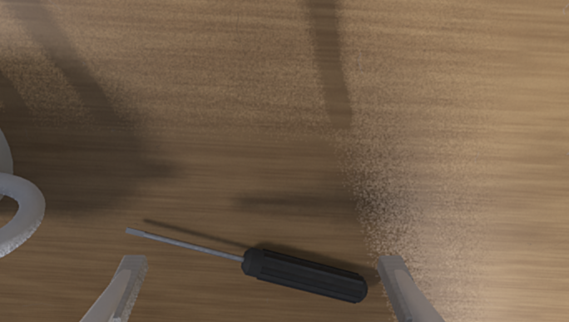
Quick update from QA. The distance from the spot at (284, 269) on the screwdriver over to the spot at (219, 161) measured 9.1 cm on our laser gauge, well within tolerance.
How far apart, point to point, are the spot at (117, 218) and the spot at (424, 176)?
21.3 cm.
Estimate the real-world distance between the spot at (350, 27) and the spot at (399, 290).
13.5 cm.
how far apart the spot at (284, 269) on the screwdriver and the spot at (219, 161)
9.1 cm.
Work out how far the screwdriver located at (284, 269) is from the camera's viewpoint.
25 cm.
